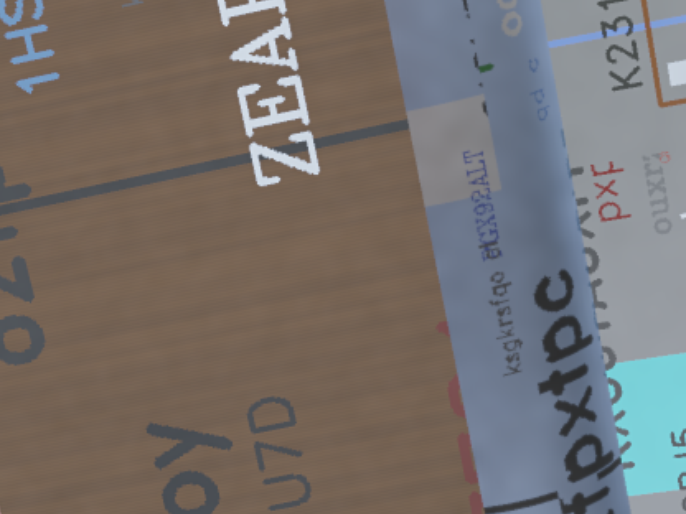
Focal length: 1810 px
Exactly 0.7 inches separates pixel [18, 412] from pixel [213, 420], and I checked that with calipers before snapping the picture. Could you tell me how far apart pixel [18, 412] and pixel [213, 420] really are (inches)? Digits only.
0.7
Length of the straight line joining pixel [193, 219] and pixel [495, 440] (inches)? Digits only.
4.8
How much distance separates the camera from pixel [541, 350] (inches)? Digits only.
10.7
